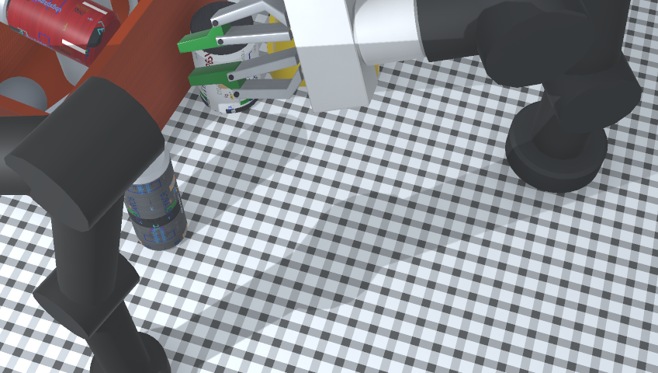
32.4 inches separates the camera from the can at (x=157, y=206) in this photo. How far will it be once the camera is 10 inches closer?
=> 22.4 inches
